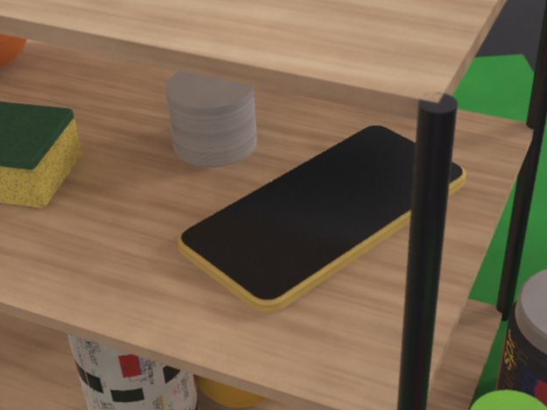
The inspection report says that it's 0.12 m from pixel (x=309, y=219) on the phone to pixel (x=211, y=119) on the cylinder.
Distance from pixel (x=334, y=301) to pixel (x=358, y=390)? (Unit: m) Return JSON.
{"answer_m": 0.08}

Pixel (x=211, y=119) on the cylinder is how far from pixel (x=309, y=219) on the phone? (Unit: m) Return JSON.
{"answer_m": 0.12}

